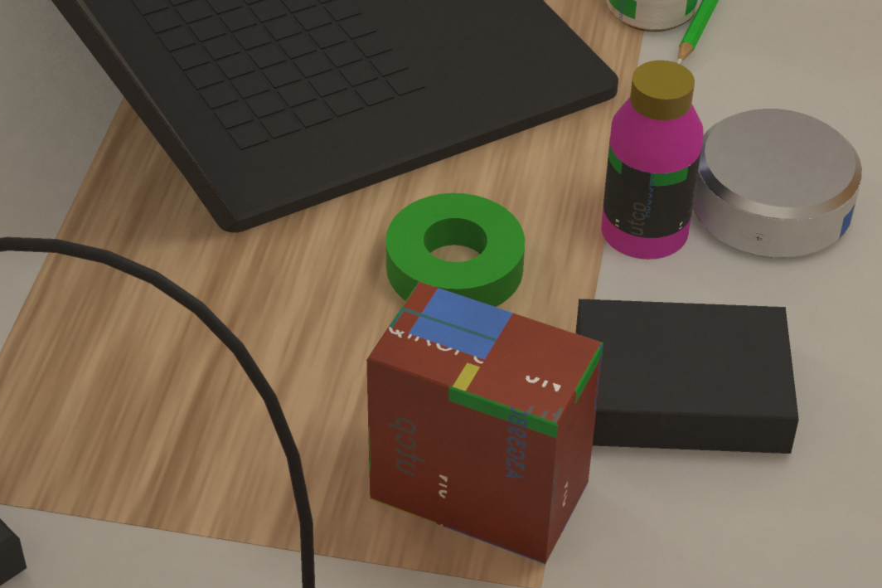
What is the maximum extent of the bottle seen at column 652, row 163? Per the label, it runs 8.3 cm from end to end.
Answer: 8.3 cm.
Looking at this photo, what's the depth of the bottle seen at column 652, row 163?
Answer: 71.6 cm.
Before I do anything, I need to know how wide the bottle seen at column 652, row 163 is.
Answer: 3.5 cm.
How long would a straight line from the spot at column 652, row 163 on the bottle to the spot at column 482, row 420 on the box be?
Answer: 15.9 cm.
